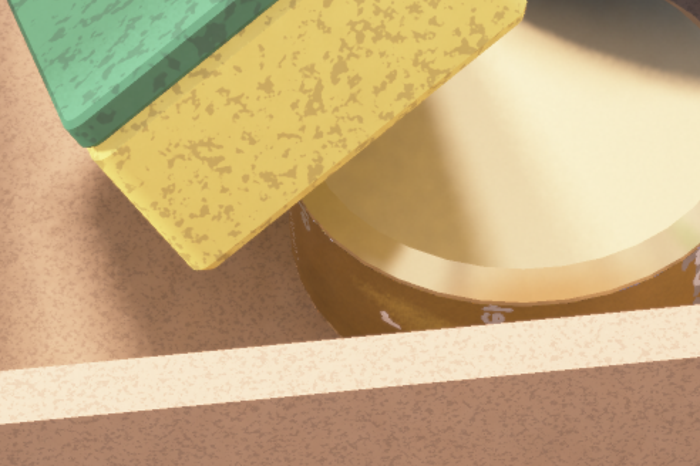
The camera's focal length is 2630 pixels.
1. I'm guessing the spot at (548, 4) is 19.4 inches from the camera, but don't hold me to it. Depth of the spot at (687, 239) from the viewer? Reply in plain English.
Estimated at 17.6 inches.
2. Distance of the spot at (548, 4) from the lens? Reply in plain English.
Around 19.1 inches.
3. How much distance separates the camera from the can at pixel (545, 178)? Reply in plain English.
Looks like 17.9 inches.
